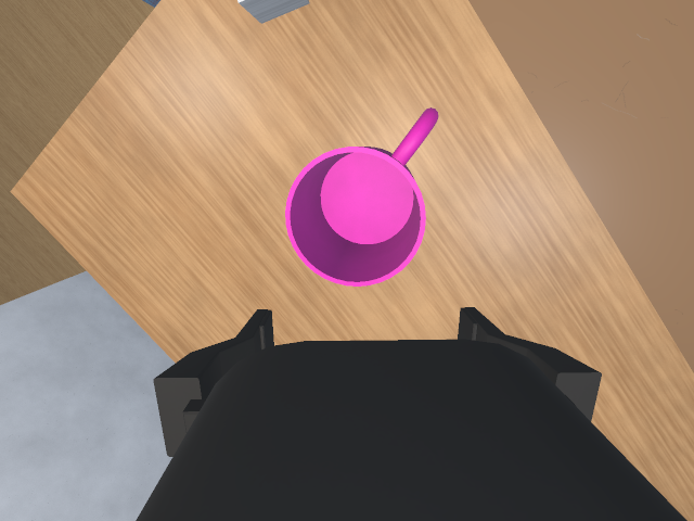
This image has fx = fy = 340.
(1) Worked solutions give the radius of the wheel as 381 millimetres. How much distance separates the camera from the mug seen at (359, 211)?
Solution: 283 millimetres.
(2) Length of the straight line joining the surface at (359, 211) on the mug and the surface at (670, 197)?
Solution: 234 millimetres.
